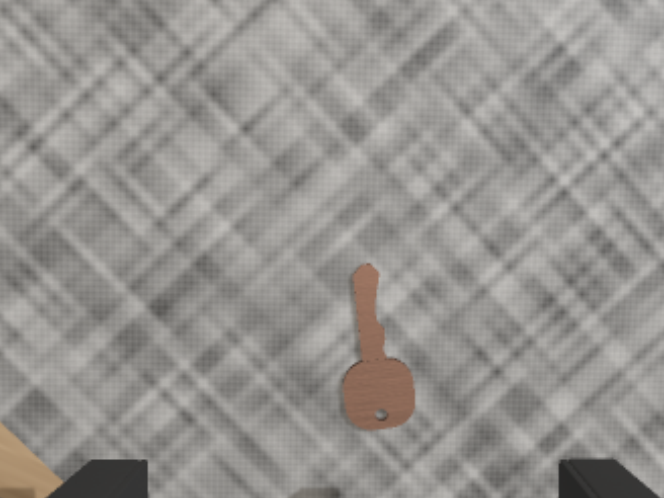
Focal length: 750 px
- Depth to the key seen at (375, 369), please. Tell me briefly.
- I'd estimate 9 inches.
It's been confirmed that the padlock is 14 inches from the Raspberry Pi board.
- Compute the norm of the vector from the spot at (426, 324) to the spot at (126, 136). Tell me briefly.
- 4.2 inches or so.
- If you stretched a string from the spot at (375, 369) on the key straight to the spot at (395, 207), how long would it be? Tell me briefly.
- It comes to 2 inches.
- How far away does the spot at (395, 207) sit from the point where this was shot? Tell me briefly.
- 9 inches from the camera.
